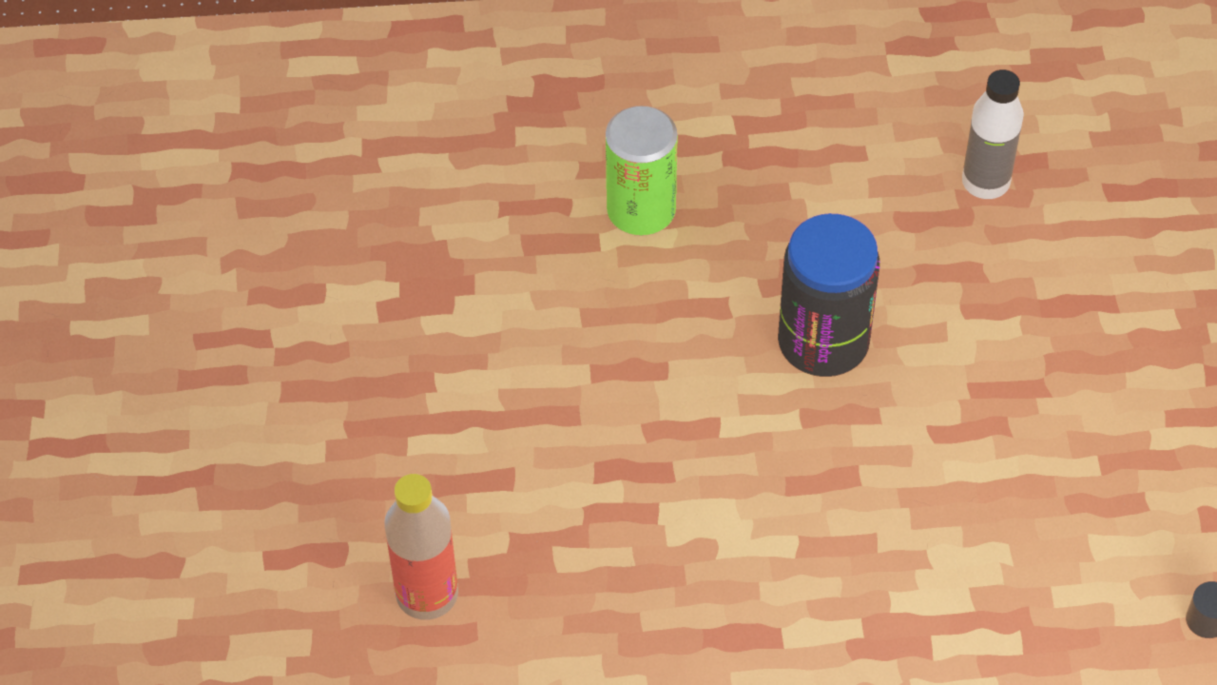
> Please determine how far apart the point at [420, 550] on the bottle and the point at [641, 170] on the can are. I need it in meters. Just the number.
0.45
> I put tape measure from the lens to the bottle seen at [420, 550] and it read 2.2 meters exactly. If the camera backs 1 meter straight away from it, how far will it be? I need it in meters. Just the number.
3.2
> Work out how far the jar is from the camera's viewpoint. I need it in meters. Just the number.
2.33
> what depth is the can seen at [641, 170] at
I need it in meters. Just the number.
2.44
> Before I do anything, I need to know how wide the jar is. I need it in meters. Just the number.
0.08
